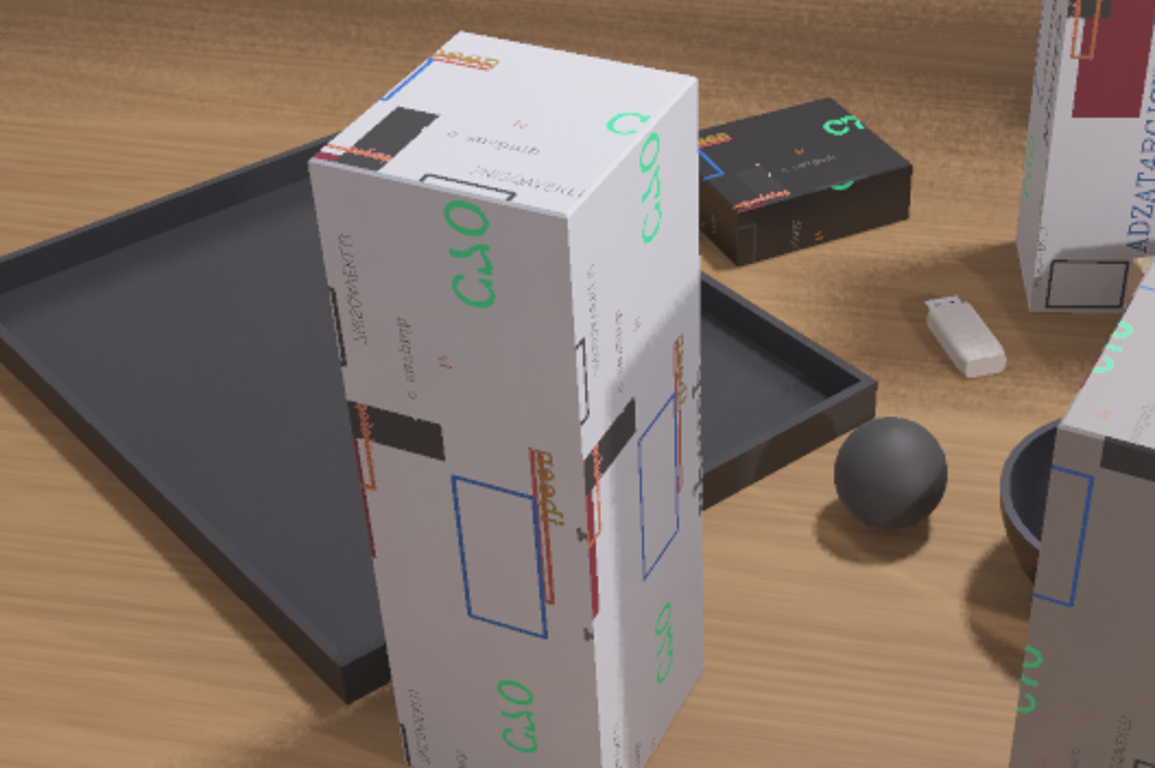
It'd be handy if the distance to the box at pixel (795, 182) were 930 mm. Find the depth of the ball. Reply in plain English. That's 643 mm.
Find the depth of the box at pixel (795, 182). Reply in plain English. I'd say 799 mm.
